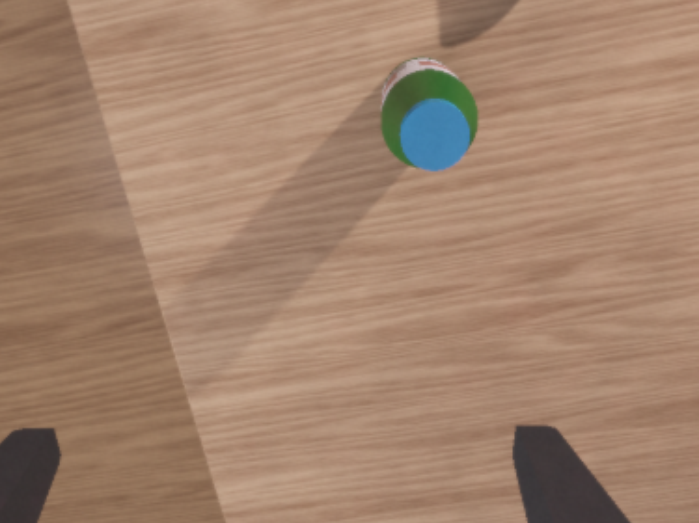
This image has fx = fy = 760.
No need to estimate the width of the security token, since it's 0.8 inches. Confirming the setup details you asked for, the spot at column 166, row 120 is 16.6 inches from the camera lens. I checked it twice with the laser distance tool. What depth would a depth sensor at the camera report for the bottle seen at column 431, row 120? 11.3 inches
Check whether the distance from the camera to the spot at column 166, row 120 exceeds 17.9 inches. no
